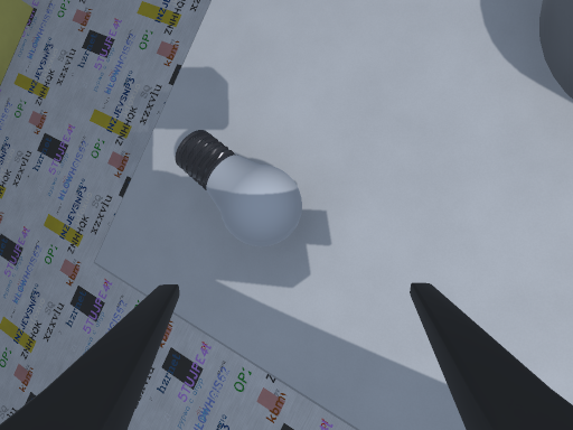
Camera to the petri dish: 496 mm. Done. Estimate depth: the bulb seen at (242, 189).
Depth: 190 mm.
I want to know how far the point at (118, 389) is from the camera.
It's roughly 69 mm from the lens.
